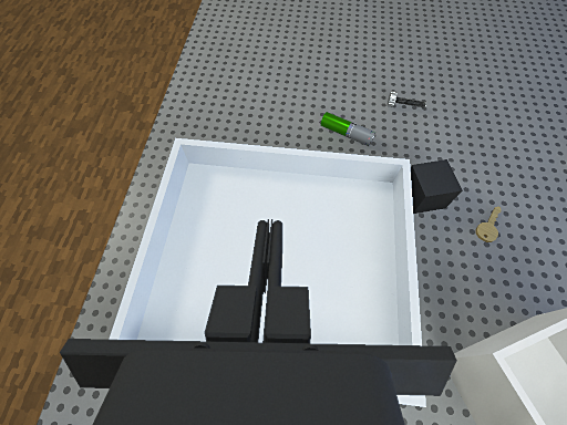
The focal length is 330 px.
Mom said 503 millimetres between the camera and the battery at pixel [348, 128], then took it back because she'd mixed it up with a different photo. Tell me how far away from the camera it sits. 391 millimetres.
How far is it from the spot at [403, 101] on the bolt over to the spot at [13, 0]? 2712 millimetres.
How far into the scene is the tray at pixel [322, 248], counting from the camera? 338 millimetres.
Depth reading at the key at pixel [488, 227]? 348 millimetres.
